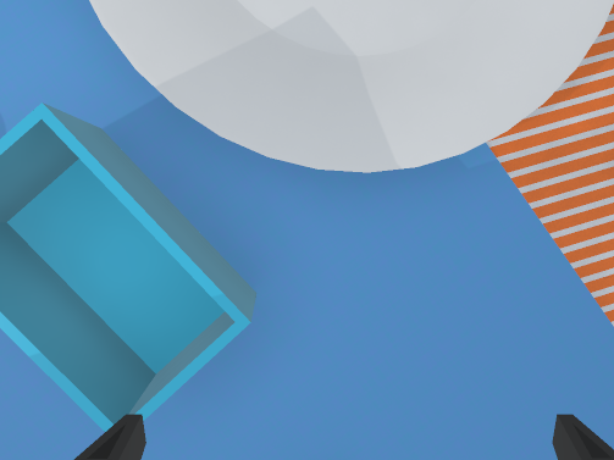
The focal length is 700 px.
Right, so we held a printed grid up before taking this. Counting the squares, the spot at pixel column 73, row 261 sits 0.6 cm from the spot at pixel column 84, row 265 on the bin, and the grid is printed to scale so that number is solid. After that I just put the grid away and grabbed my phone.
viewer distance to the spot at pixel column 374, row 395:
40.2 cm
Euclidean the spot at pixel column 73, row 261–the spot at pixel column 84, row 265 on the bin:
0.6 cm
